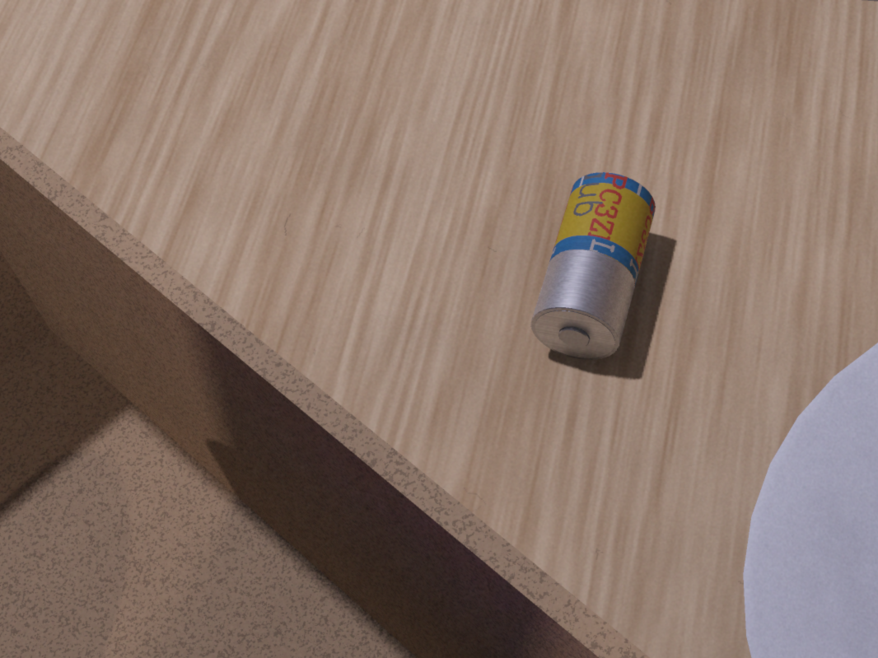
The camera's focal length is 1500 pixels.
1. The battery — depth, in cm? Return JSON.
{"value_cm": 42.3}
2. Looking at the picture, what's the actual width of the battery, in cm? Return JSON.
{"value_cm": 2.5}
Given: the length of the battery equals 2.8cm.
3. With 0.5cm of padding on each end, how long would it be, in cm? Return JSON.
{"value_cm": 3.8}
